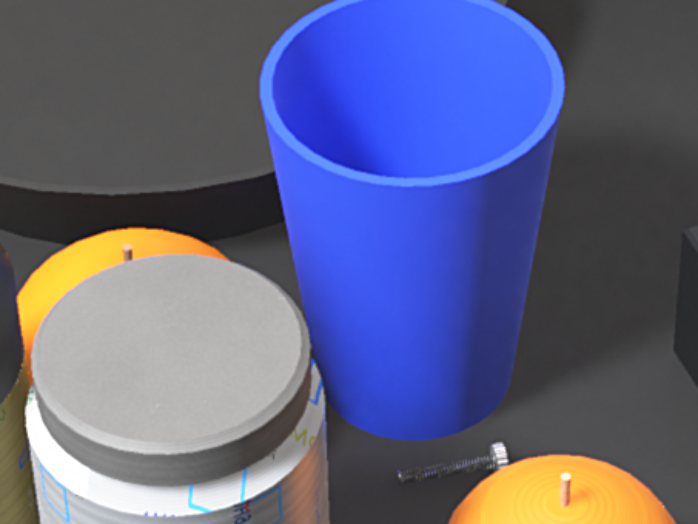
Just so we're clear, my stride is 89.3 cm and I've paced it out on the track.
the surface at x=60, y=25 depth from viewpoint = 100.5 cm
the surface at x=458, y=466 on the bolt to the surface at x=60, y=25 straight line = 23.4 cm
